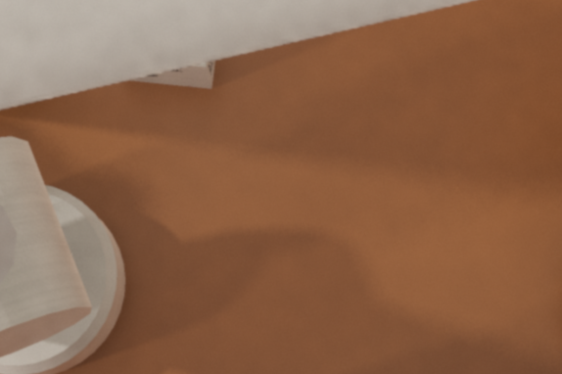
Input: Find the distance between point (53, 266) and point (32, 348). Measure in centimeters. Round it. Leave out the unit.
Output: 9
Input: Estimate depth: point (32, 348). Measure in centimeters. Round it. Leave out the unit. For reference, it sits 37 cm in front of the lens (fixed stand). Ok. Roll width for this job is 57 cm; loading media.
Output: 37
